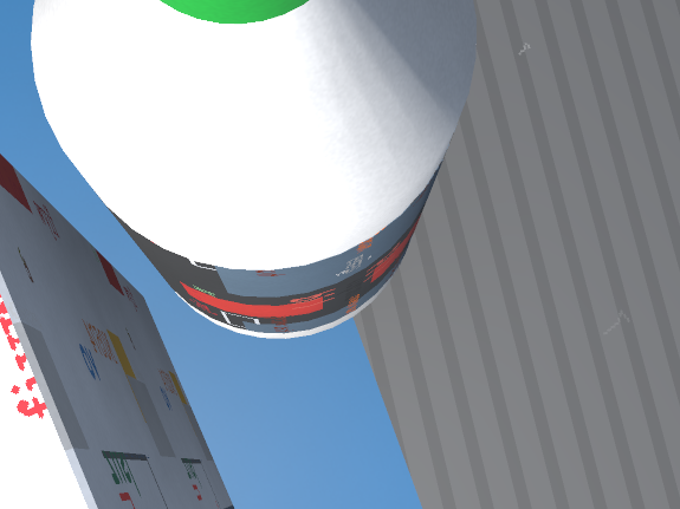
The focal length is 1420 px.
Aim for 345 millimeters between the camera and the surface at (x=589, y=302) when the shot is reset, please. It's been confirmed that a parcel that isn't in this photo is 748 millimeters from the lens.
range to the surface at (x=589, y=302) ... 360 millimeters
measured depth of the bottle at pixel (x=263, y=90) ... 186 millimeters
